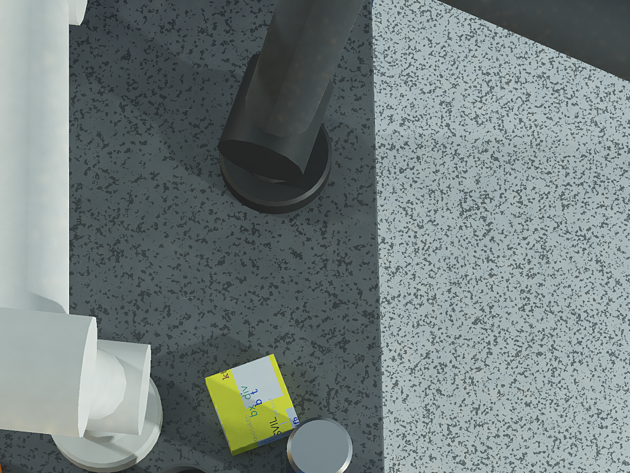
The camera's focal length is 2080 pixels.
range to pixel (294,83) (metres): 2
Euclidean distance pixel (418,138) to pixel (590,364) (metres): 0.4
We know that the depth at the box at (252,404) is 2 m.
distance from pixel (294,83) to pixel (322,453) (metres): 0.3
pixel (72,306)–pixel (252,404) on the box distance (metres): 0.2
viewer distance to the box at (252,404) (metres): 2
